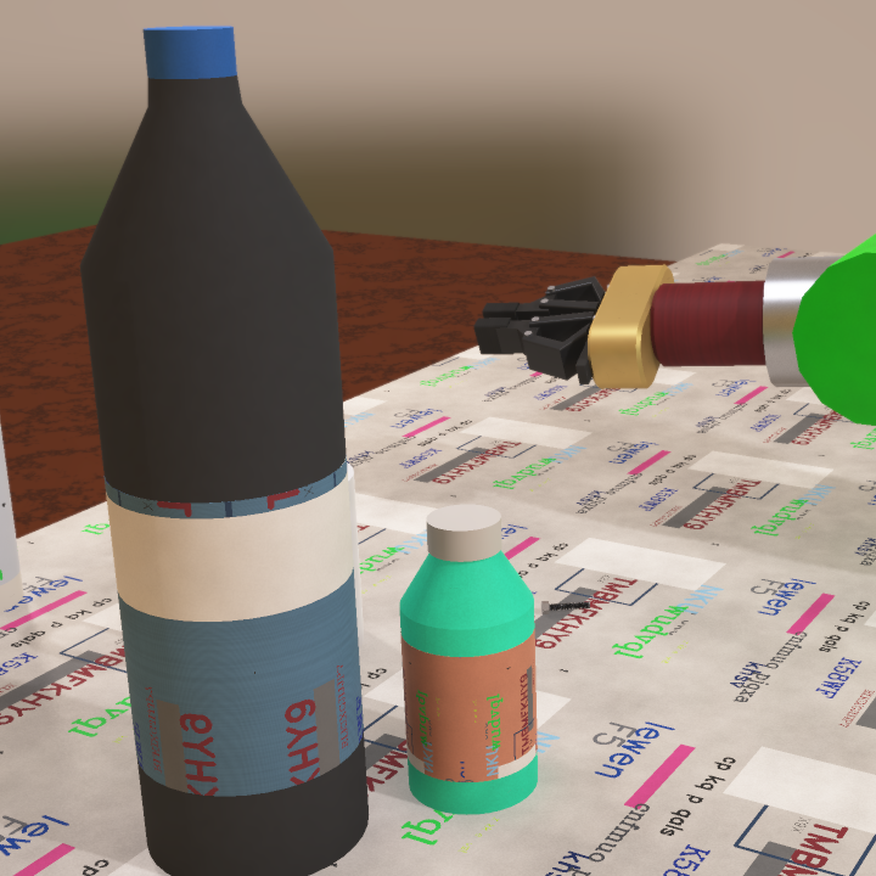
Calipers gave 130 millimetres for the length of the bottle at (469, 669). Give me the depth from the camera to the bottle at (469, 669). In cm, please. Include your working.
True size = 13.0 cm (your figure)
Edge pixels: (462, 505), (475, 814)
Apparent size = sqrt((475 - 462)^2 + (814 - 505)^2) = 309 px
Focal length ≈ 1490 px
Depth = focal length * true size / apparent size = 1490 * 13.0 / 309 = 62.7 cm
